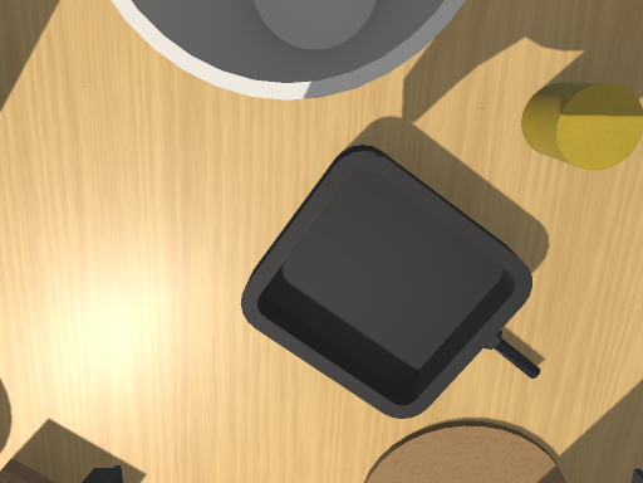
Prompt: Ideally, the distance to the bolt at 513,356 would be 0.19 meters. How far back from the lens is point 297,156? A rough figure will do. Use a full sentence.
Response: Seen from the camera, point 297,156 lies at a depth of 0.21 meters.

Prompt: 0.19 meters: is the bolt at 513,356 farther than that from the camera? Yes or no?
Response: yes

